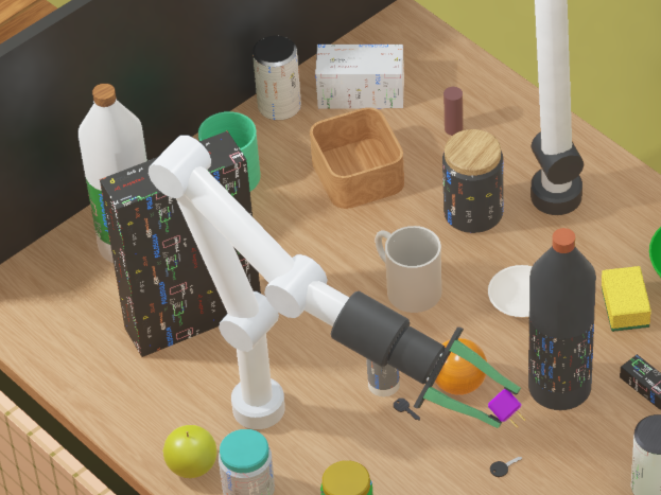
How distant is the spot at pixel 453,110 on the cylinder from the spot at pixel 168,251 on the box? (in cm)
57 cm.
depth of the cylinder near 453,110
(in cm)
394 cm.
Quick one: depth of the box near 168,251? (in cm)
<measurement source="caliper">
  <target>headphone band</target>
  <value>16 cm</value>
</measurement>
358 cm.
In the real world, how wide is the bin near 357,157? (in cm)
13 cm.
